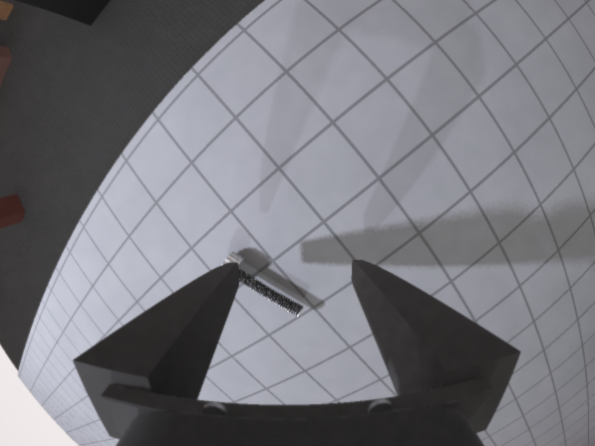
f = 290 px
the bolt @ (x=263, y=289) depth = 0.199 m
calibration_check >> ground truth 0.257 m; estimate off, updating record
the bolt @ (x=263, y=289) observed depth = 0.257 m
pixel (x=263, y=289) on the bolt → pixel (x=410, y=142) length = 0.183 m
